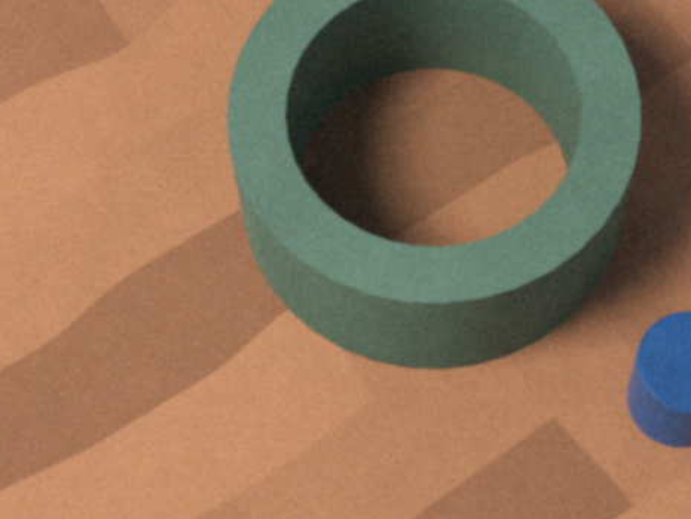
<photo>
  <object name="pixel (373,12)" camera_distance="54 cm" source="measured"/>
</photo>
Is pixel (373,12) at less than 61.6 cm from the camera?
Yes
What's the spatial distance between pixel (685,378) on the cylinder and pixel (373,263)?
Around 8.3 cm
